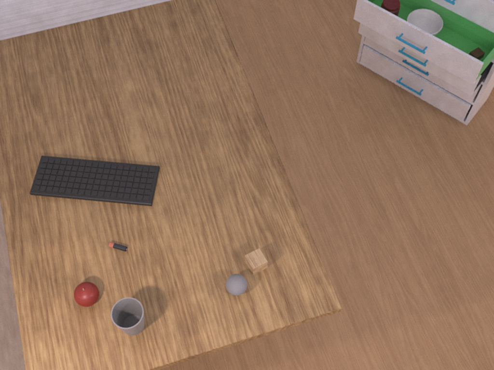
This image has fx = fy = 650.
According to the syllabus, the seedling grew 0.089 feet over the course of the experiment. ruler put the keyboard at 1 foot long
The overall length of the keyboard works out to 1 foot.
